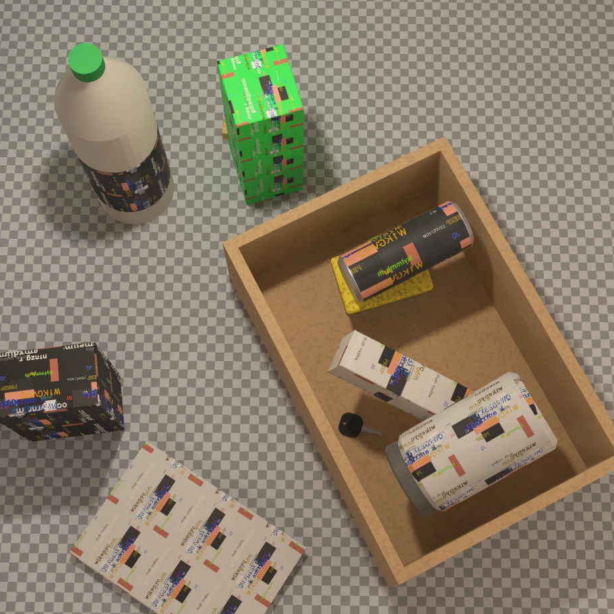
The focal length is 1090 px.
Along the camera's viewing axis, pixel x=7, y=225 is 124.2 cm out.
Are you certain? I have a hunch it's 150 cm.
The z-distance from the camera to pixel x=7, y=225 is 124.2 cm.
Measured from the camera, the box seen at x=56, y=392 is 103.4 cm away.
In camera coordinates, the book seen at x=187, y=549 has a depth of 113.6 cm.
